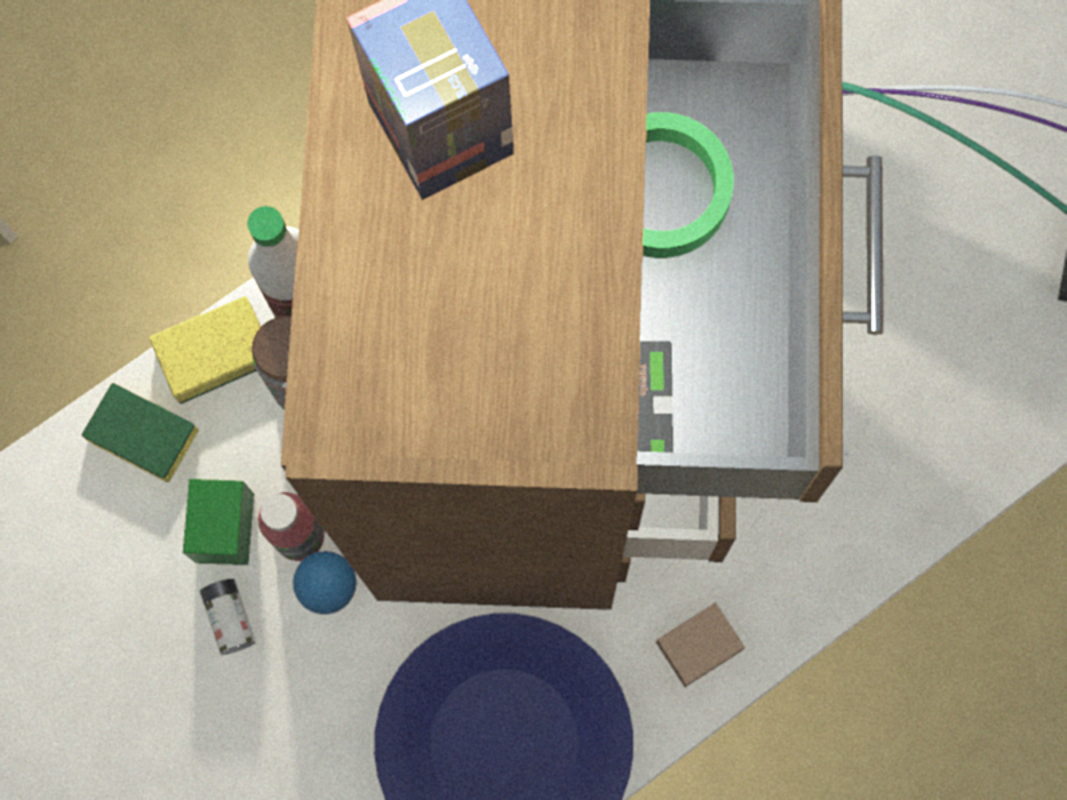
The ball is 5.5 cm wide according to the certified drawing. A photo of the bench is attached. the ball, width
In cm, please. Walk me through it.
True size ≈ 5.5 cm (given)
So the width is 5.5 cm.
